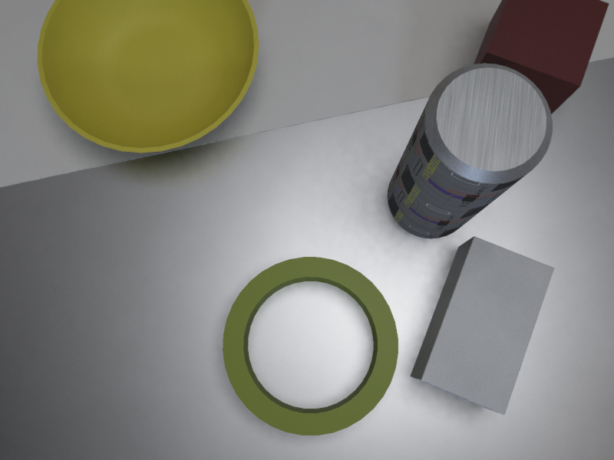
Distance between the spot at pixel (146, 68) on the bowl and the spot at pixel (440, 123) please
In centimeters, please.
22.5cm.
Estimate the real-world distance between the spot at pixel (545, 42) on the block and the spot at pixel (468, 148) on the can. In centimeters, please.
13.7cm.
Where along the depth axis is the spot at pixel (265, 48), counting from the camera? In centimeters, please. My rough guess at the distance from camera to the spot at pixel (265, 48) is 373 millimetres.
39.1cm.
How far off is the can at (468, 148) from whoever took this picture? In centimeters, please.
23.7cm.
